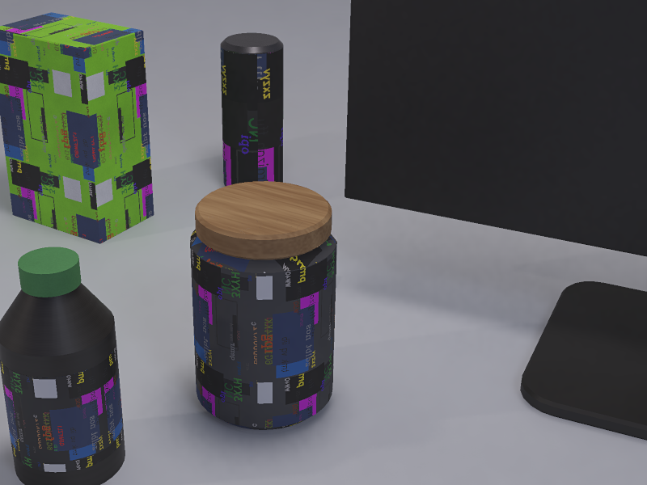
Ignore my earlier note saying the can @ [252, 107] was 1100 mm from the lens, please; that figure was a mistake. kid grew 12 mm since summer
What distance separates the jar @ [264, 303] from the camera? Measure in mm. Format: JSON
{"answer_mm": 553}
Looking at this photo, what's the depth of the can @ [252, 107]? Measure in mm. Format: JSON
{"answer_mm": 858}
